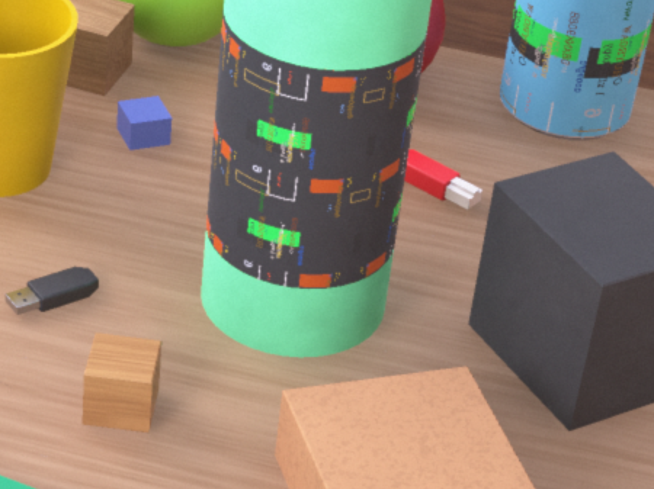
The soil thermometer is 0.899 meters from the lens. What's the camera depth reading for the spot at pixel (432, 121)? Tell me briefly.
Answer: Maybe 1.099 meters.
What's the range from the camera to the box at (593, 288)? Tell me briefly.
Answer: Close to 0.859 meters.
